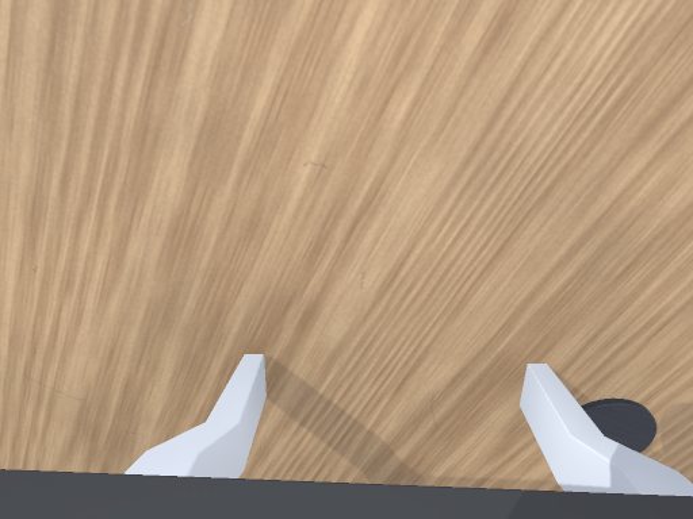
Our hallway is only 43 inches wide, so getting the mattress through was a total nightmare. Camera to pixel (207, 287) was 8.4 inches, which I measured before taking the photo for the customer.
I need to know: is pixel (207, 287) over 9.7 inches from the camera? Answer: no
